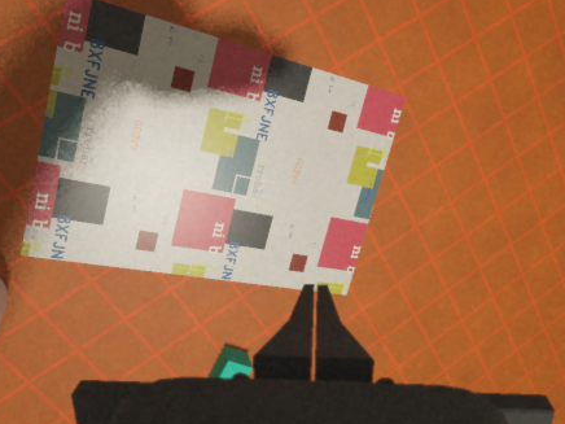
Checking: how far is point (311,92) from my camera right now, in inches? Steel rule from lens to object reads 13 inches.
13 inches

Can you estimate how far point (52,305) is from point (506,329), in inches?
~15.6 inches

